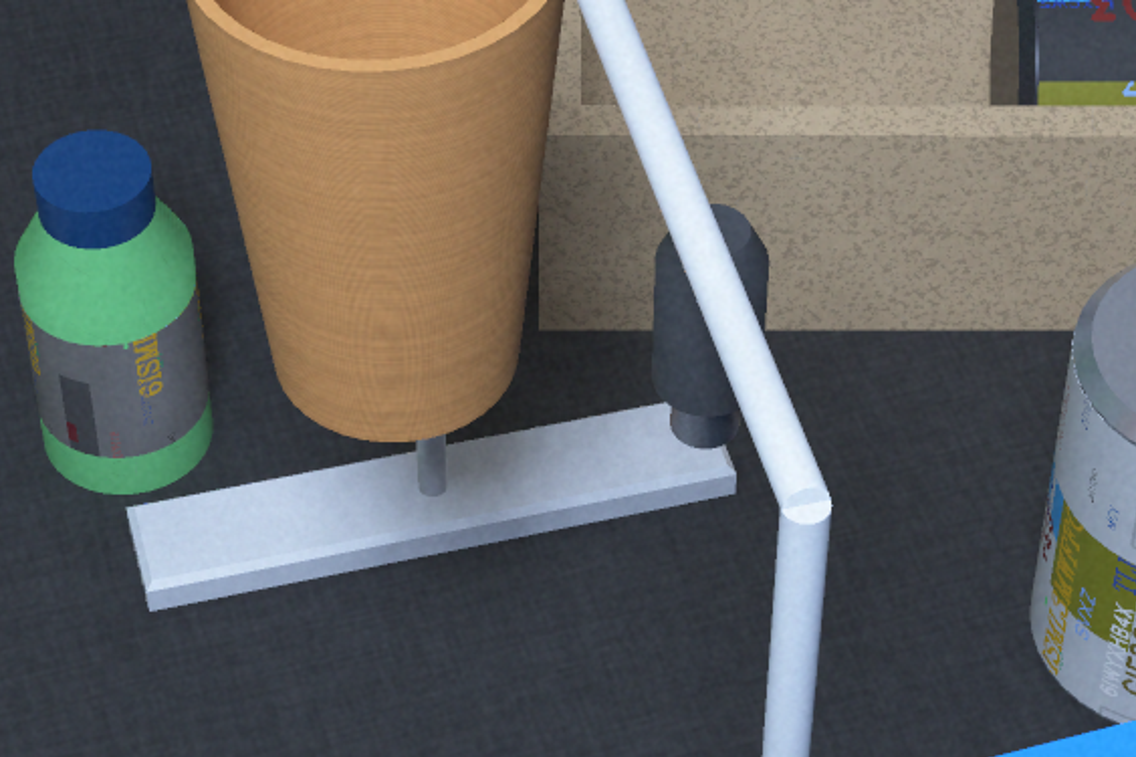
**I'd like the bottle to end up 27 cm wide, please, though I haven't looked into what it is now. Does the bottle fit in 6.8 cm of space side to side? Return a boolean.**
True

